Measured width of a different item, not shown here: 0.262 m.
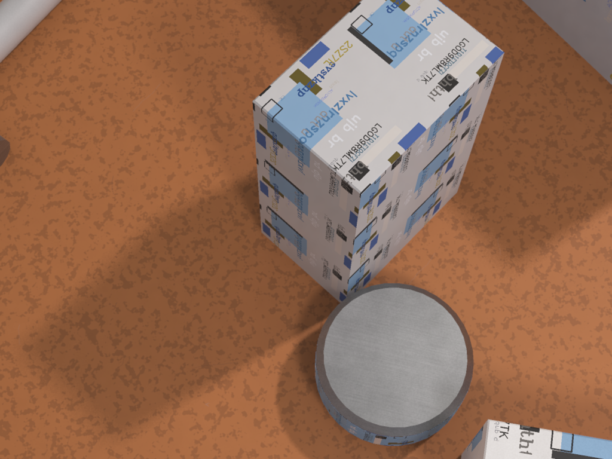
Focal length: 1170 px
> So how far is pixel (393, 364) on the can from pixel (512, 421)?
0.08 m.
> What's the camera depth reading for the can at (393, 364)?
0.624 m.
